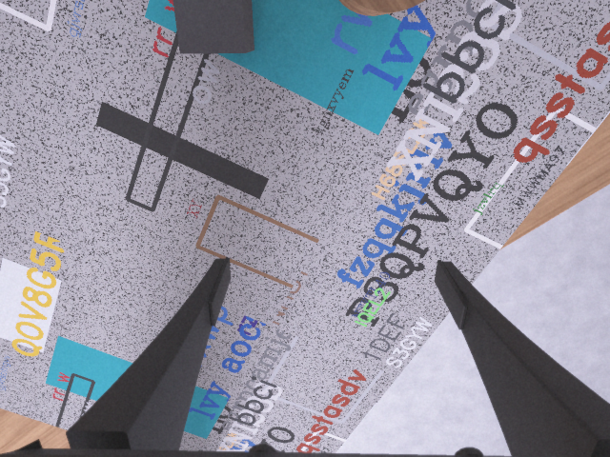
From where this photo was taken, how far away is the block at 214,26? Approx. 185 millimetres.
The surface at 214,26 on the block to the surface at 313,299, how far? Approx. 176 millimetres.
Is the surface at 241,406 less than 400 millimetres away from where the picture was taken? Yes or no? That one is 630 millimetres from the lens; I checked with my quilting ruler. No.
